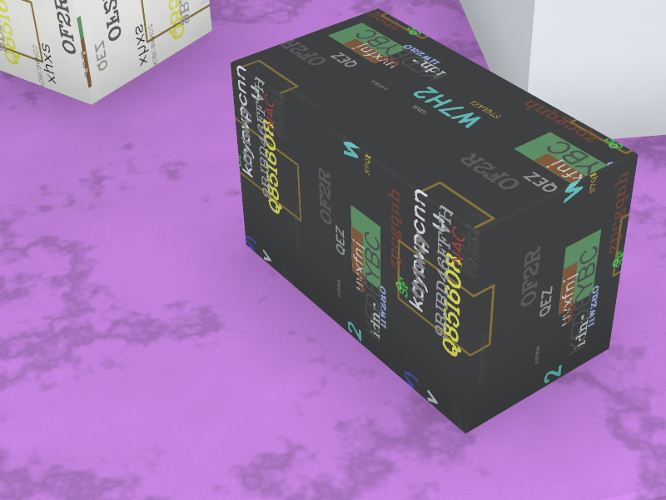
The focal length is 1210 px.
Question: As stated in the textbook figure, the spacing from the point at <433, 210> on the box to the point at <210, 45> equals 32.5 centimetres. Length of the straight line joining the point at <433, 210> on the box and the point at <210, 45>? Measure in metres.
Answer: 0.325 m

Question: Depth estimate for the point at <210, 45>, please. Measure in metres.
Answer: 0.698 m

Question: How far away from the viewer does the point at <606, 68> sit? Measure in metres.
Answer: 0.582 m

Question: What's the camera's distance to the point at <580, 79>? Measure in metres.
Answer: 0.584 m

